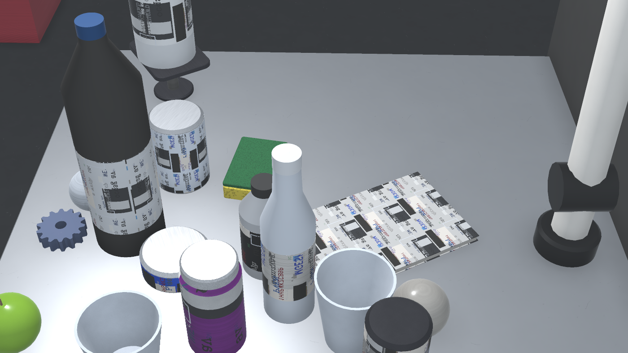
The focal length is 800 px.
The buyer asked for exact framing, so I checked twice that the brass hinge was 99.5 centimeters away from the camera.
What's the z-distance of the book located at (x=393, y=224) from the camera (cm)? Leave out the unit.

103.1

